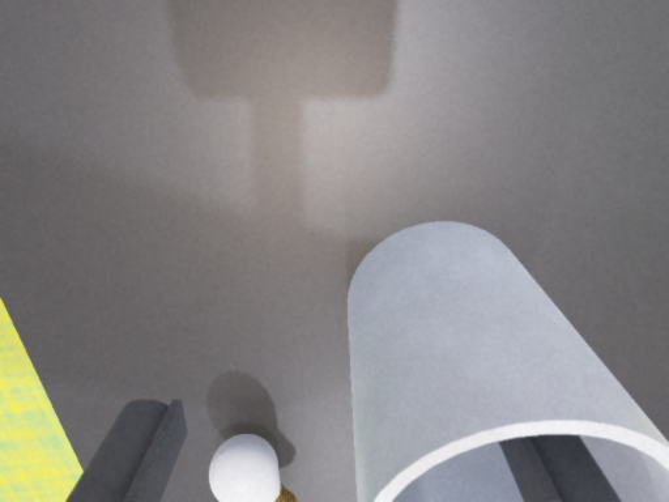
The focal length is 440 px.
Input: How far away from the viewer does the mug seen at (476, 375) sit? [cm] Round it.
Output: 9cm
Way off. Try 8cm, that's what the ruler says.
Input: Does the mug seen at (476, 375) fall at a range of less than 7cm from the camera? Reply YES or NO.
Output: NO
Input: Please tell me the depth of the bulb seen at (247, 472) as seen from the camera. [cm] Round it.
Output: 16cm
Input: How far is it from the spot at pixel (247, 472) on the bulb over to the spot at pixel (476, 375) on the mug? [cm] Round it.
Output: 12cm
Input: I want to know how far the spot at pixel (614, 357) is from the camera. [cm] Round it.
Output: 17cm
